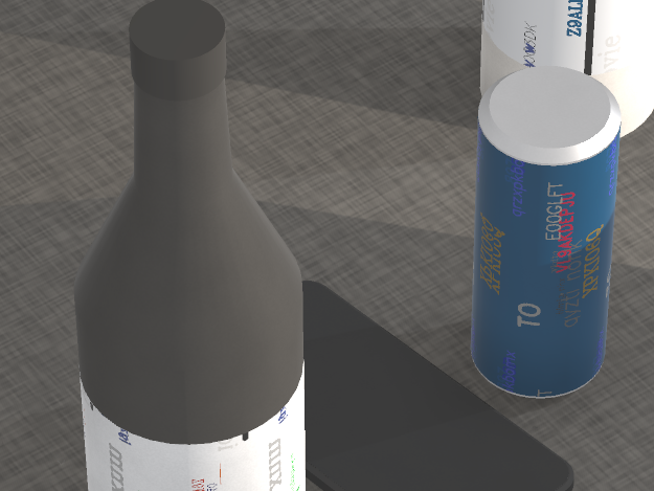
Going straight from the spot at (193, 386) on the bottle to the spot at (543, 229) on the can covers 22 centimetres.
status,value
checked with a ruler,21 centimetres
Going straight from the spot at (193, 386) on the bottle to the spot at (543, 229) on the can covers 21 centimetres.
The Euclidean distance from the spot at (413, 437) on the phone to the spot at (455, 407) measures 2 centimetres.
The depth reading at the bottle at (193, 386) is 122 centimetres.
